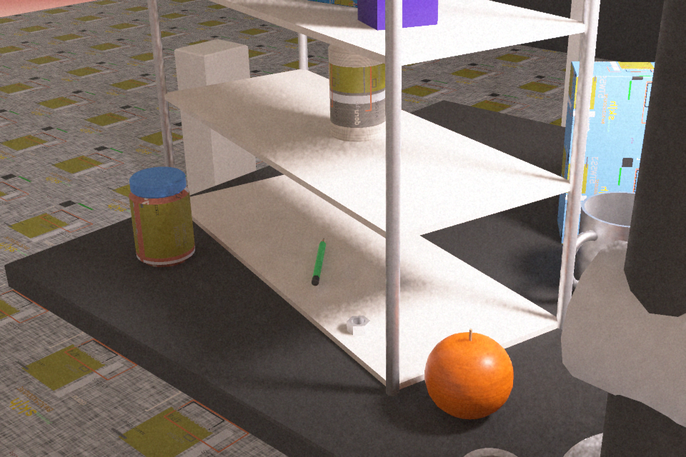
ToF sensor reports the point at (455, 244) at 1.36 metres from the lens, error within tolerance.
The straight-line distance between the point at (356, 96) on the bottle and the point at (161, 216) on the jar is 0.33 metres.
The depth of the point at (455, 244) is 1.36 metres.
